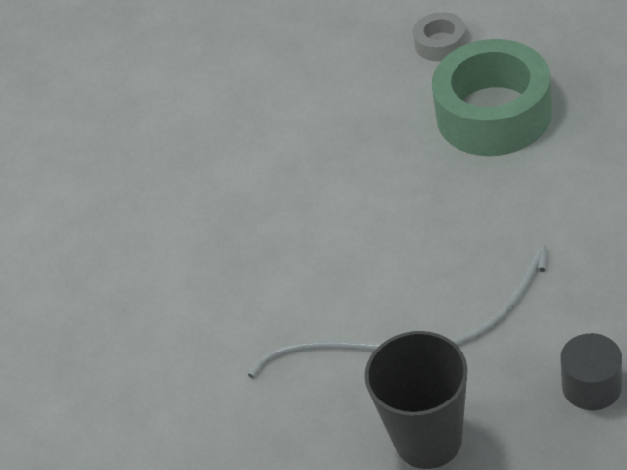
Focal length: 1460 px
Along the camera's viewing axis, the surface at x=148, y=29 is 159.4 cm out.
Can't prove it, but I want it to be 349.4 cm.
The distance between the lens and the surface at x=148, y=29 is 159.4 cm.
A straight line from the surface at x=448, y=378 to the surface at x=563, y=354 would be 9.7 cm long.
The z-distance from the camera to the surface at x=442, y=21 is 150.3 cm.
